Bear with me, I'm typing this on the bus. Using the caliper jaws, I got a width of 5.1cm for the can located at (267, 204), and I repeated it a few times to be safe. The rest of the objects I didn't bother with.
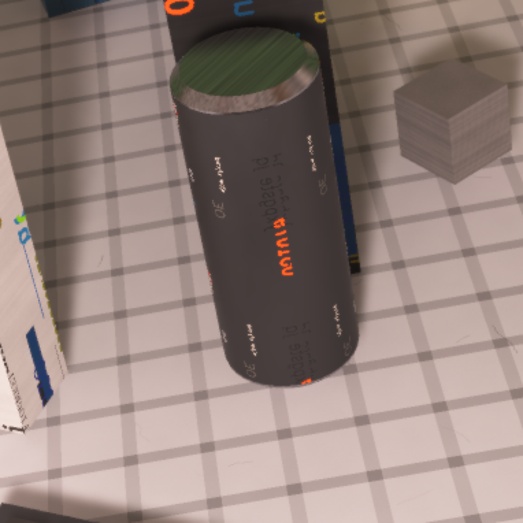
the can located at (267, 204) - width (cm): 5.1
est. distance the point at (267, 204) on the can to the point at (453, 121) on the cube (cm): 15.4
